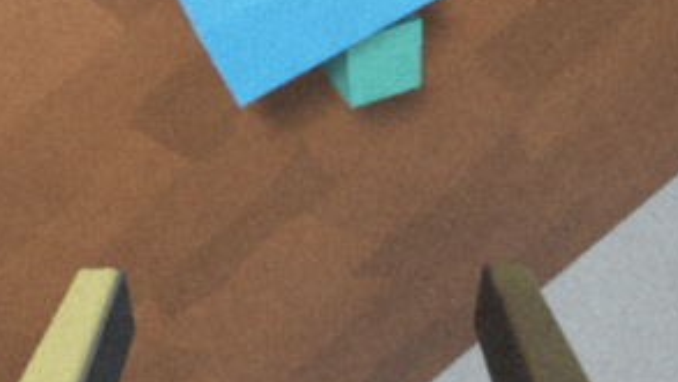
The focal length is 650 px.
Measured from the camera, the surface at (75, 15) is 34 centimetres away.
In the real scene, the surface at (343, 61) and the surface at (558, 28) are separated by 21 centimetres, point to point.
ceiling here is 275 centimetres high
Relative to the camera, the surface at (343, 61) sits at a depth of 38 centimetres.
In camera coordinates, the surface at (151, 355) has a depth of 55 centimetres.
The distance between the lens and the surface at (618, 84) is 57 centimetres.
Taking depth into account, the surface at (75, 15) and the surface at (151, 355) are 32 centimetres apart.
